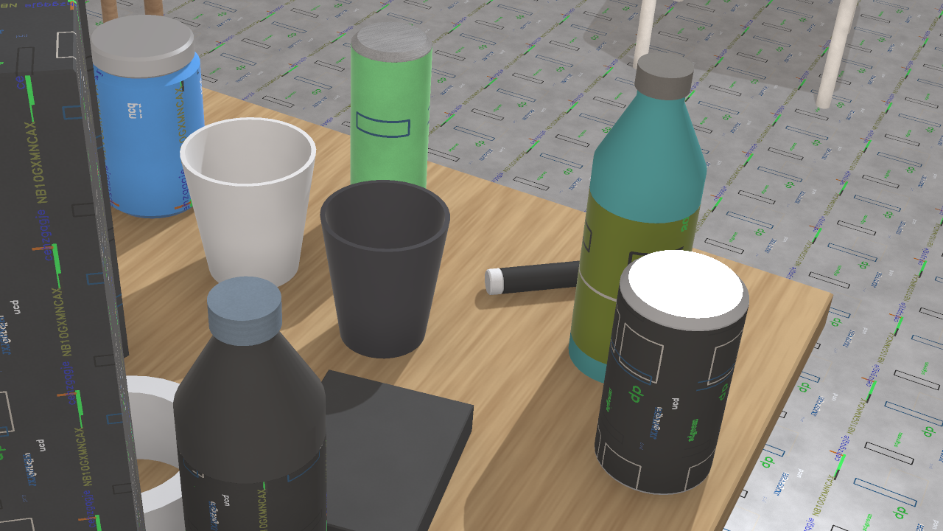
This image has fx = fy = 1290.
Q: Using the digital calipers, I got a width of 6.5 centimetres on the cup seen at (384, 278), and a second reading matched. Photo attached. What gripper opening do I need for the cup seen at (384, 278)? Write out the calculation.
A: Real span = 6.5 cm (from the question)
So the width is 6.5 cm.
